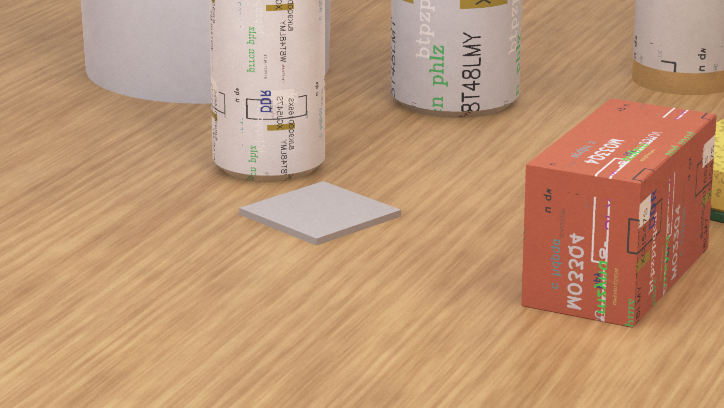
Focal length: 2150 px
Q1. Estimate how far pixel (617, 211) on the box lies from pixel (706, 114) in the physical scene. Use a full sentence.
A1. A string stretched from pixel (617, 211) on the box to pixel (706, 114) would measure 11.6 cm.

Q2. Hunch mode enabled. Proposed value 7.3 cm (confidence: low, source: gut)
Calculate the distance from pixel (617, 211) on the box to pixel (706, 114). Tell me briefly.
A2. Straight-line distance, pixel (617, 211) on the box to pixel (706, 114): 11.6 cm.

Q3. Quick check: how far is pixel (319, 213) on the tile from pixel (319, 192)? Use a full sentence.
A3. Between pixel (319, 213) on the tile and pixel (319, 192), the distance is 3.2 cm.

